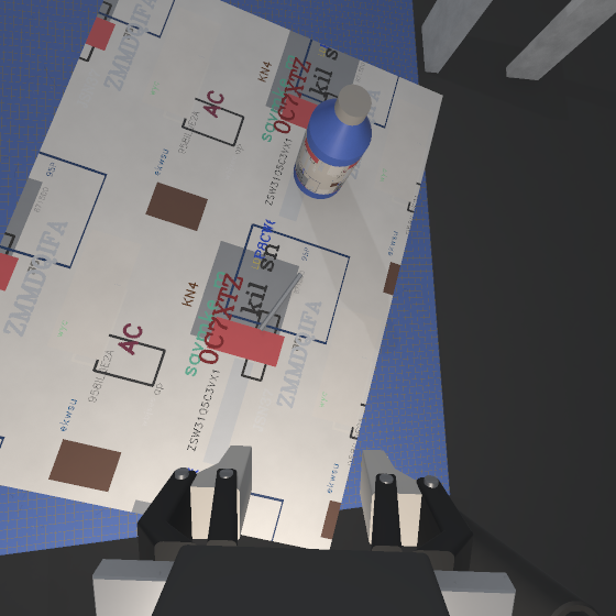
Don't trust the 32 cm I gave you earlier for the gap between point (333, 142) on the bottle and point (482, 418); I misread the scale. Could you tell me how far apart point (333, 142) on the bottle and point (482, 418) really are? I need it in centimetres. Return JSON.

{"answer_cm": 133}

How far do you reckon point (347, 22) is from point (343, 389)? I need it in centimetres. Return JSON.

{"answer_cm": 47}

